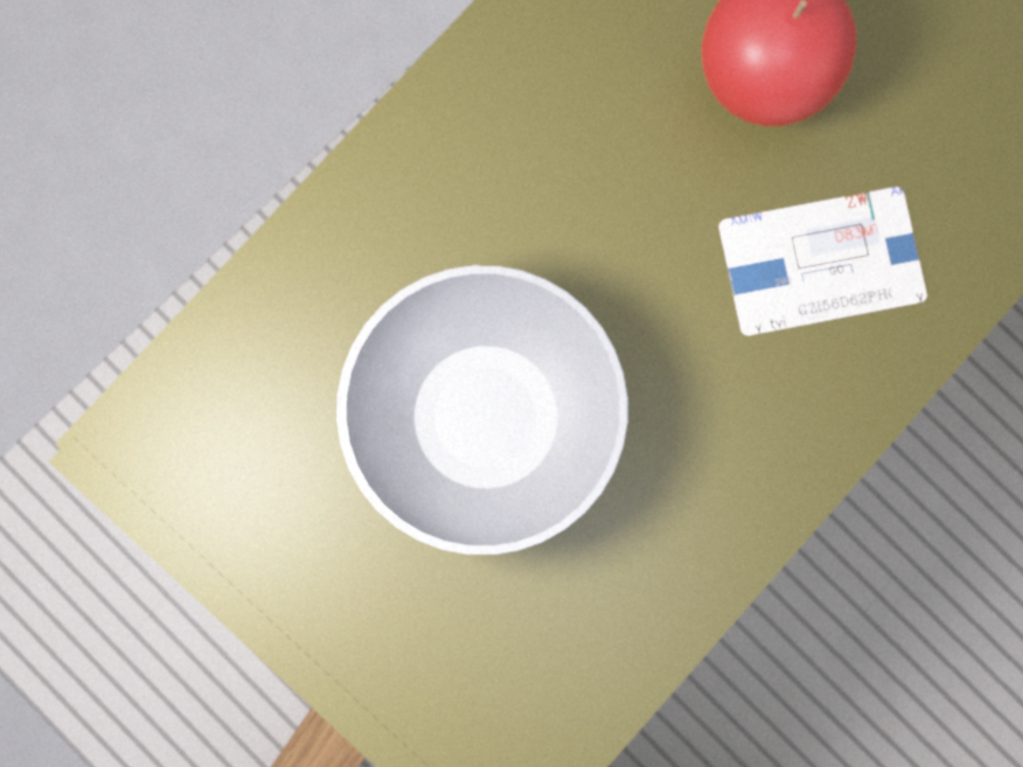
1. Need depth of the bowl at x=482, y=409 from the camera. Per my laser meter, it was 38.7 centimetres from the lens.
I'll go with the given 38.7 centimetres.
